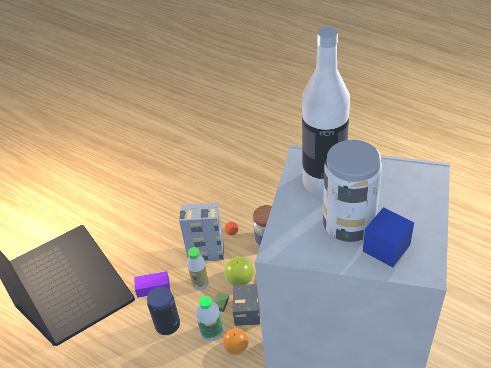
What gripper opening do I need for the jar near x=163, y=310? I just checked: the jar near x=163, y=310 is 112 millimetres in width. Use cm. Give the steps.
Actual size = 11.2 cm, as given
There's nothing to calculate: the width is 11.2 cm.
